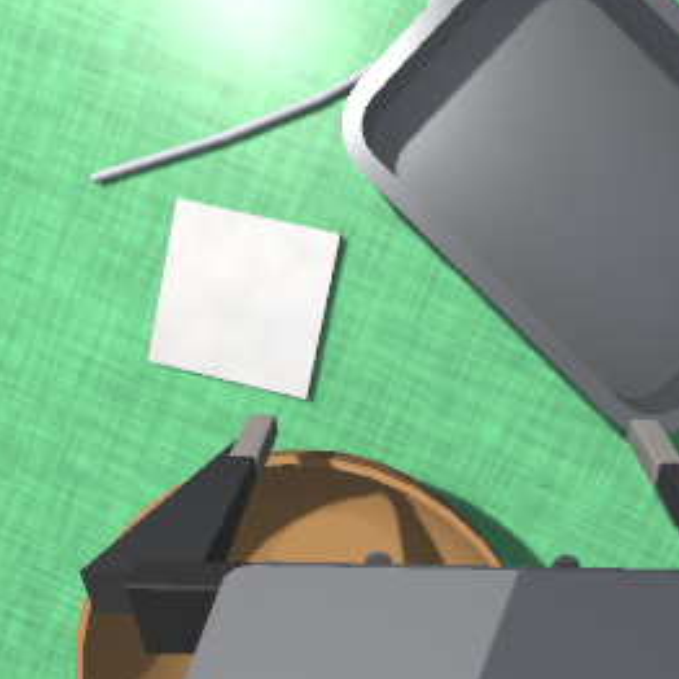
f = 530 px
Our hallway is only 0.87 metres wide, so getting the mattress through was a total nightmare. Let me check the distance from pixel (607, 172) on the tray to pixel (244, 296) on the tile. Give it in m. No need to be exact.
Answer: 0.17 metres
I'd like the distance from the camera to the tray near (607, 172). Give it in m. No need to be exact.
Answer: 0.2 metres
